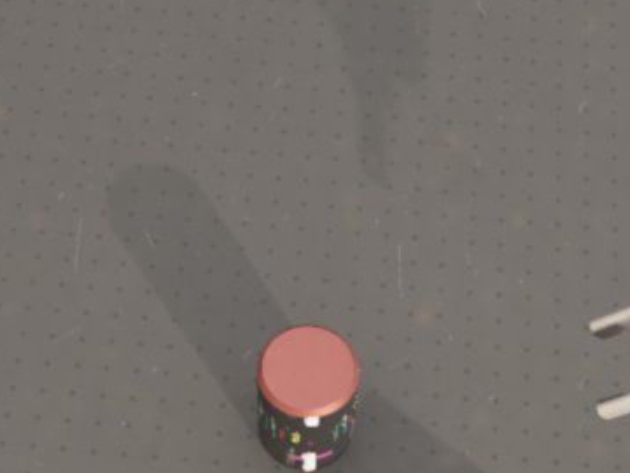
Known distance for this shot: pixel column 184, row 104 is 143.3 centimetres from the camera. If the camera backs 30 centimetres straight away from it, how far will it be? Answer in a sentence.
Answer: That would be 173.3 centimetres.
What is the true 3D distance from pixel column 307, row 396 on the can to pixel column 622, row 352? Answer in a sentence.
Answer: The 3D distance between pixel column 307, row 396 on the can and pixel column 622, row 352 comes to 30.5 centimetres.
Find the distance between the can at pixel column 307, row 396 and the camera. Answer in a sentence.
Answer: The can at pixel column 307, row 396 sits 116.4 centimetres from the camera.
